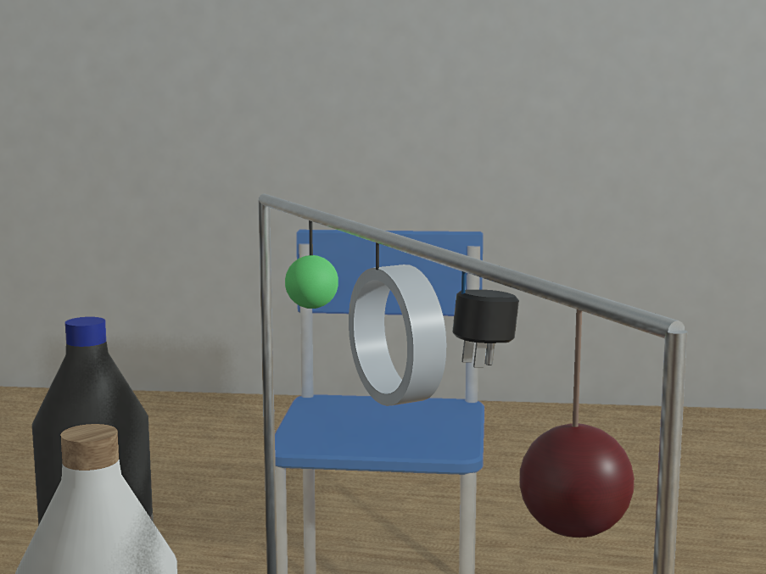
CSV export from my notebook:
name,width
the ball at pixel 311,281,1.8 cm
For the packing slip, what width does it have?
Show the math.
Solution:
True size = 1.8 cm, as given
No estimate is needed, so the answer is 1.8 cm.
